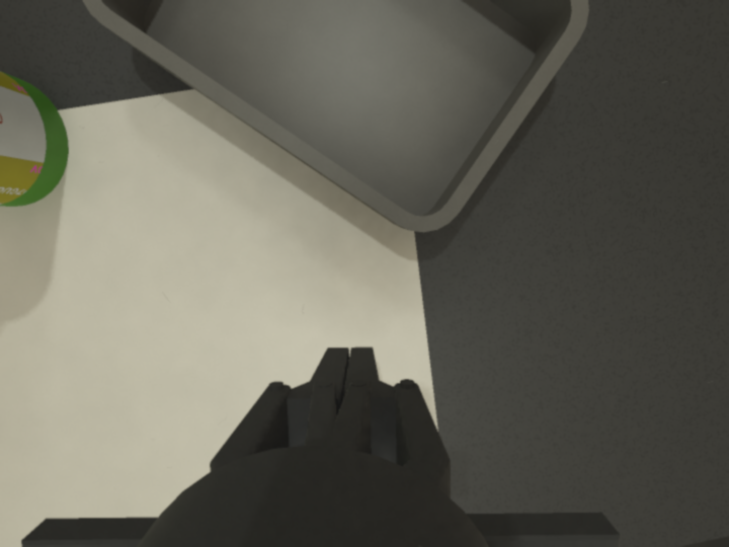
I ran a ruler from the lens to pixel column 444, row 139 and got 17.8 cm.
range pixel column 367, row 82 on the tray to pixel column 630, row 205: 13.6 cm
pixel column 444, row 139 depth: 17.8 cm
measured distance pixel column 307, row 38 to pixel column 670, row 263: 20 cm
